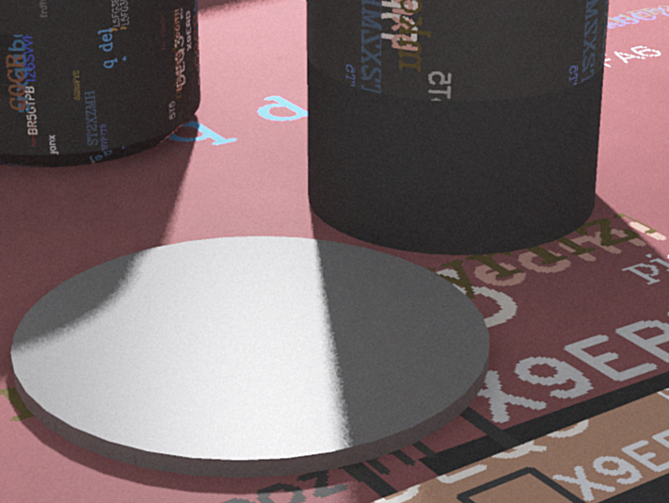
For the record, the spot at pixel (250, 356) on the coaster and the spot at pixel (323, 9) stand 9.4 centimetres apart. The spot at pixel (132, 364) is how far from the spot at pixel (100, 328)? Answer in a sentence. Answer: I get 1.8 centimetres.
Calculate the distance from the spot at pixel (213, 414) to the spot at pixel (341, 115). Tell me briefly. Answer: 10.2 centimetres
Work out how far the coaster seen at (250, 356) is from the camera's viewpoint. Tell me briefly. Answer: 35 centimetres.
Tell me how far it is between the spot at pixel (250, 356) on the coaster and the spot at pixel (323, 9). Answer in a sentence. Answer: It comes to 9.4 centimetres.
